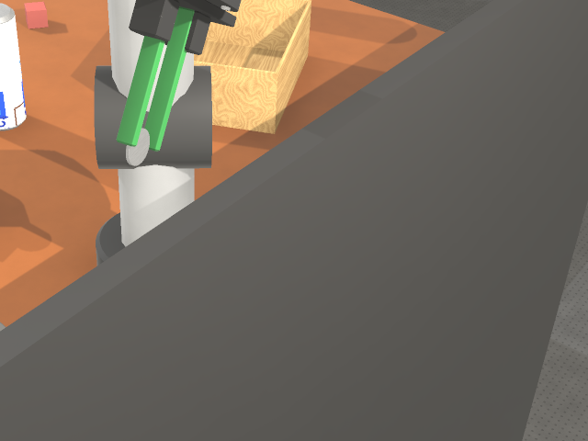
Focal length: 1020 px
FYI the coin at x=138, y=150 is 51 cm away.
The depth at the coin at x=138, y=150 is 51 cm.
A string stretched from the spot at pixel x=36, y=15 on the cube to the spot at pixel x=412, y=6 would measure 238.5 cm.
